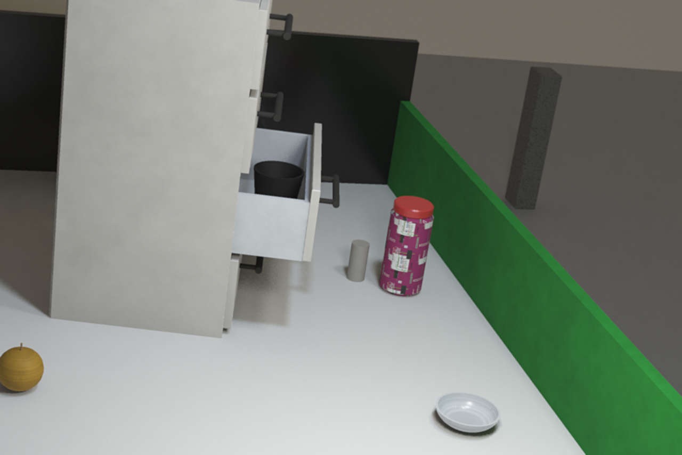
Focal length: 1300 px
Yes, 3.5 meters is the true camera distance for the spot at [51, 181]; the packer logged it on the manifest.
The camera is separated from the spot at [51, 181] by 3.5 meters.
